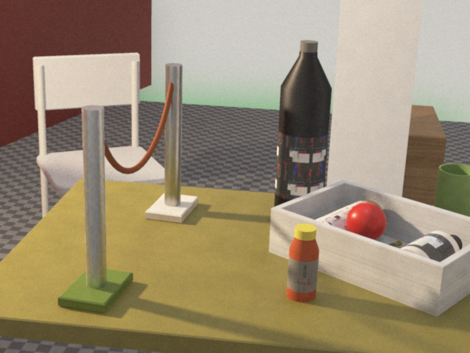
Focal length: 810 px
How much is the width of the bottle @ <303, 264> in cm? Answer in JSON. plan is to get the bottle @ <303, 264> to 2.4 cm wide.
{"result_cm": 4.2}
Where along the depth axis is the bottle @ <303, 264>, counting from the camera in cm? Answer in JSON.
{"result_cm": 113.1}
